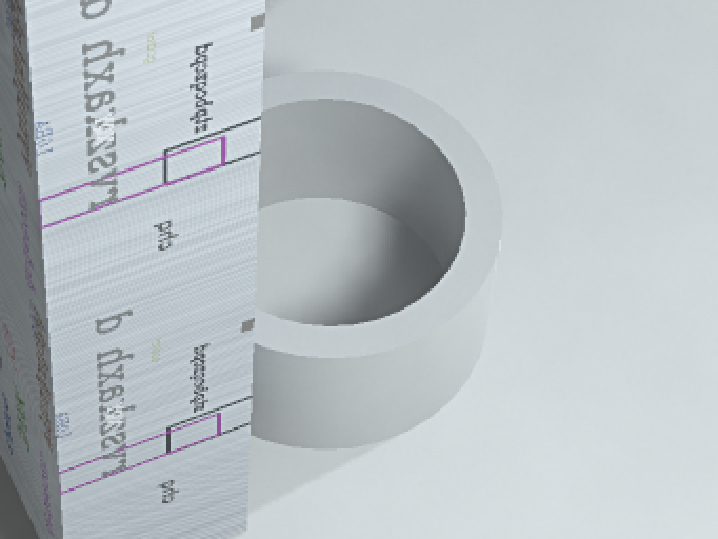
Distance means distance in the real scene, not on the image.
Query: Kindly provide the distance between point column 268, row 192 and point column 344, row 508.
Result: approx 10.4cm
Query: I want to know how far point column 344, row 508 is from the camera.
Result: Approximately 83.4cm.
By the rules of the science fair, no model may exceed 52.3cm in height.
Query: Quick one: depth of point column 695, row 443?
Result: Maybe 85.1cm.
